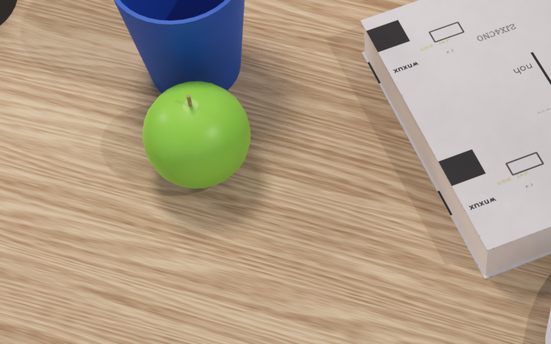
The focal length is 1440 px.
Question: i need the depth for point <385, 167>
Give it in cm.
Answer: 93.7

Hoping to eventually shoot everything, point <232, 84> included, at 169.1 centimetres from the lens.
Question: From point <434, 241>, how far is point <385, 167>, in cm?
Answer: 6.4

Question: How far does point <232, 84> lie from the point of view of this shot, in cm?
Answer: 98.4

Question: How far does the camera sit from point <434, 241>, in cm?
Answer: 90.3

